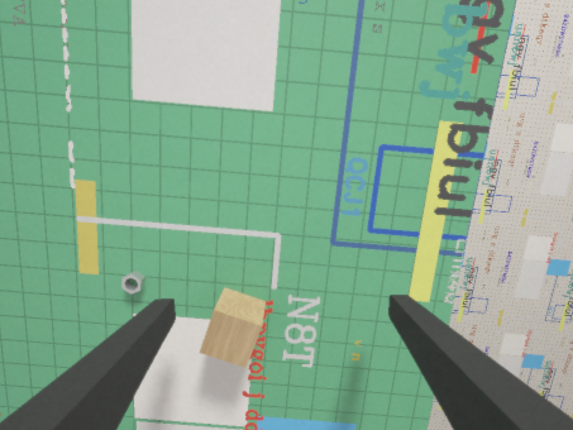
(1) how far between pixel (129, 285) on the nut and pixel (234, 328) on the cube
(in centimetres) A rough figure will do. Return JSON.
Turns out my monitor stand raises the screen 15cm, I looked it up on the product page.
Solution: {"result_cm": 6}
